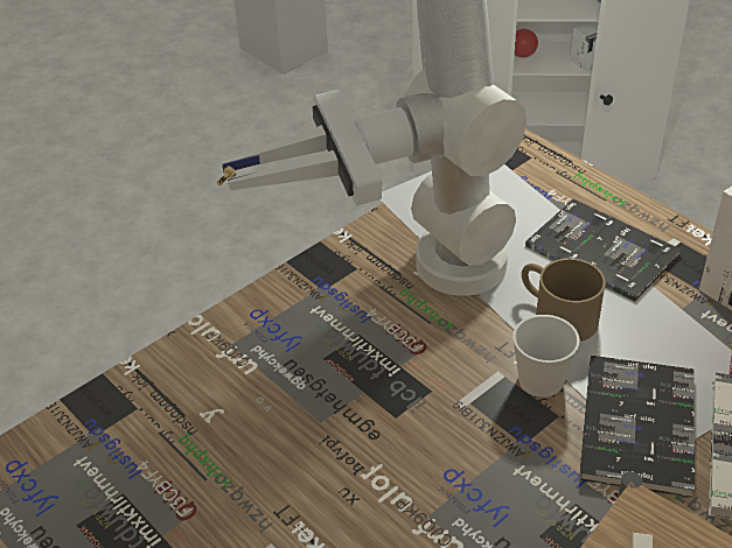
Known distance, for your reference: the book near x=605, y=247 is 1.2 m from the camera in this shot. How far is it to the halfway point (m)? 0.6
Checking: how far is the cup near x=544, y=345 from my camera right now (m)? 1.07
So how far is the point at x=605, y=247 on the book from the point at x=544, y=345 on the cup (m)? 0.18
